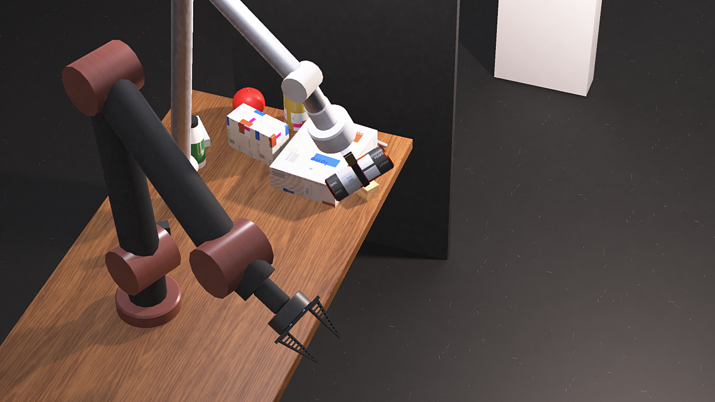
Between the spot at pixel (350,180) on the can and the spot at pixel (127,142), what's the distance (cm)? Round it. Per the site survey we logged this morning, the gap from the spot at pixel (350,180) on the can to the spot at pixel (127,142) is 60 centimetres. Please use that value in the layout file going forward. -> 60 centimetres
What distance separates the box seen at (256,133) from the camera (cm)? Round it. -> 442 centimetres
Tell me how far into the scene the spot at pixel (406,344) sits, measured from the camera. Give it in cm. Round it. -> 505 centimetres
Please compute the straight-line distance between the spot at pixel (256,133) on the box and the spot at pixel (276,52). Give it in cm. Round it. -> 78 centimetres
